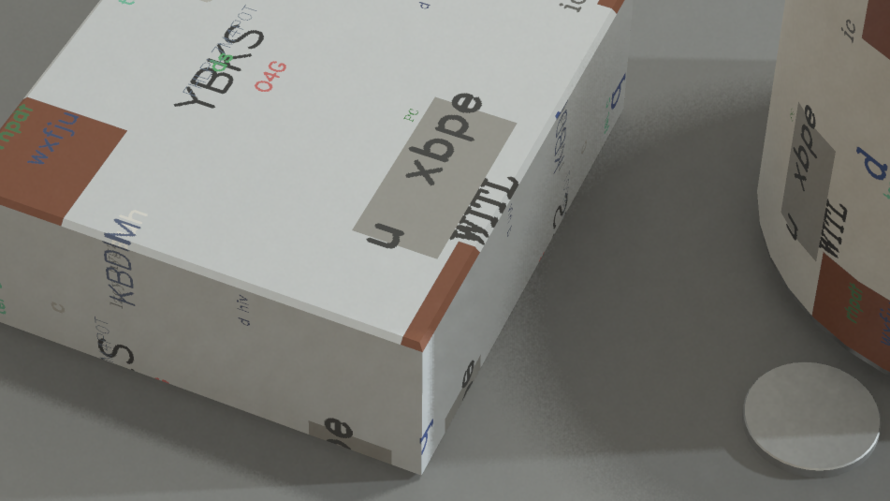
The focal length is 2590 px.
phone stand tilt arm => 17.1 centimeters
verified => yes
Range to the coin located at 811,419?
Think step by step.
Real size ~ 1.9 cm
Edge pixels: (742, 419), (880, 419)
Size in the image = 880 - 742 = 138 px
Depth = focal length * real size / size in the image = 2590 * 1.9 / 138 = 35.7 cm
